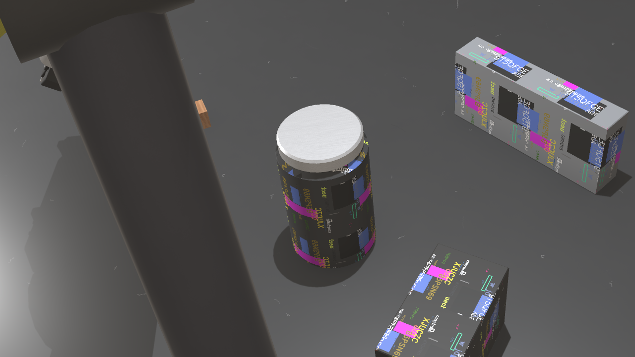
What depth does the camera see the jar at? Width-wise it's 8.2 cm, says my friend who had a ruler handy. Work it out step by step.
Actual size = 8.2 cm (as stated)
Edges: (282, 190), (371, 182)
Size in the image = √((371 - 282)² + (190 - 182)²) = 89 px
Focal length ≈ 840 px
Depth = focal length · actual size / size in the image = 840 · 8.2 / 89 = 77.4 cm
